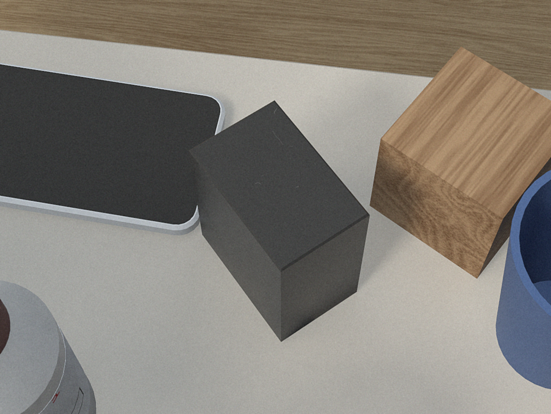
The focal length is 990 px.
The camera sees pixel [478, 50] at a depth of 1289 millimeters.
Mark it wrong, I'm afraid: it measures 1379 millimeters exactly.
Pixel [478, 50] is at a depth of 1379 millimeters.
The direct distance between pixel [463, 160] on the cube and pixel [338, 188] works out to 61 millimeters.
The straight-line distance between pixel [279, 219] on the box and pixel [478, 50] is 1059 millimeters.
